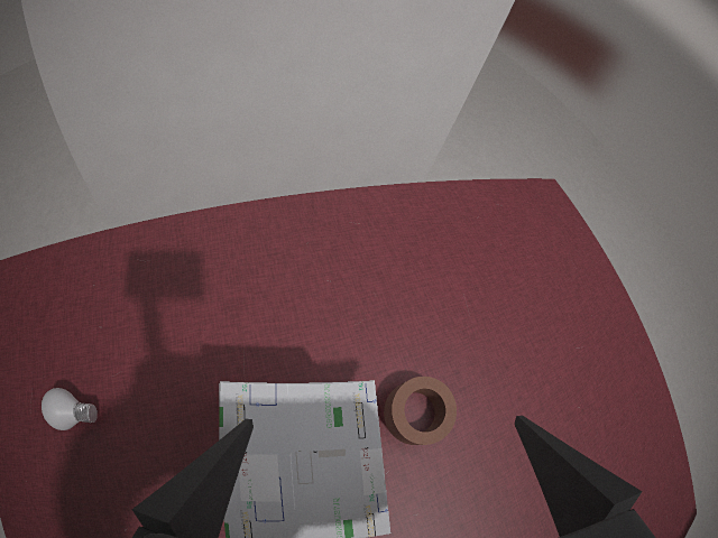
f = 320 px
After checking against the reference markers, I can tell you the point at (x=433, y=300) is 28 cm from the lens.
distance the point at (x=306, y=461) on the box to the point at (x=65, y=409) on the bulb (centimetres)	18
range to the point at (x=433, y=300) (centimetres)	28
